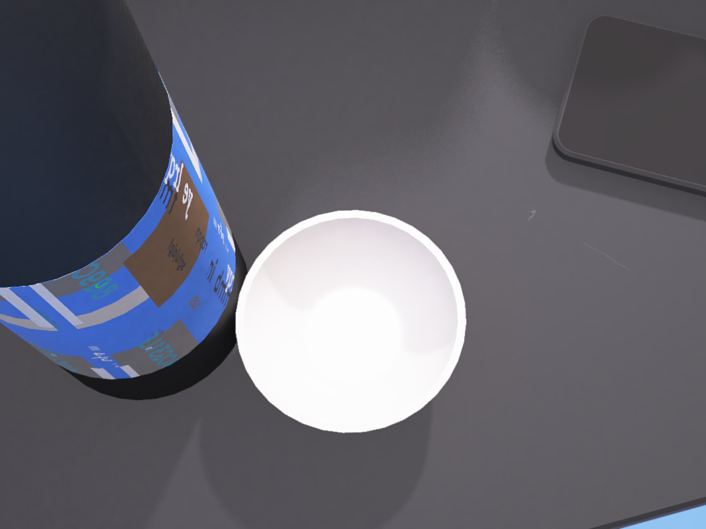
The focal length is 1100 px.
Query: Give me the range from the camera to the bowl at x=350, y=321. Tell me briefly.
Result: 452 millimetres from the camera.
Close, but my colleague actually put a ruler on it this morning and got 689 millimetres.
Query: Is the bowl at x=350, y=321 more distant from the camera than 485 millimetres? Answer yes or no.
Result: yes
